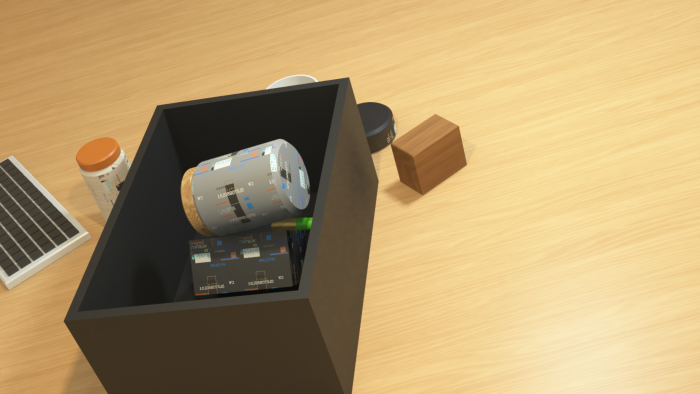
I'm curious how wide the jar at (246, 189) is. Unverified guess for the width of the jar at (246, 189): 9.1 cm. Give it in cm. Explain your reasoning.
Depth ~ 110.2 cm
Edges: (235, 152), (255, 227)
Size in pixels = sqrt((255 - 235)**2 + (227 - 152)**2) = 78 px
Focal length ~ 990 px
Physical size = depth * size in pixels / focal length = 110.2 * 78 / 990 = 8.7 cm
